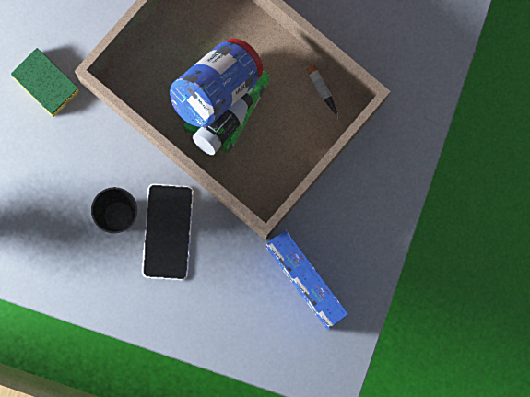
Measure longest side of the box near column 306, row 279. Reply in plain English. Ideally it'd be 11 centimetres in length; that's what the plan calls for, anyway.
Looks like 16 centimetres.
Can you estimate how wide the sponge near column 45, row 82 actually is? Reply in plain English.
Probably around 6 centimetres.
